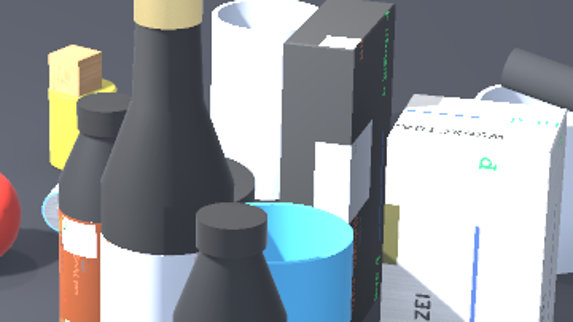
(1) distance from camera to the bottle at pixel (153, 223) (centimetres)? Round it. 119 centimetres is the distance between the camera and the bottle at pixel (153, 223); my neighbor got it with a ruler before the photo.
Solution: 119 centimetres
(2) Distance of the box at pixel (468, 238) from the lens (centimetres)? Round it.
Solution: 132 centimetres
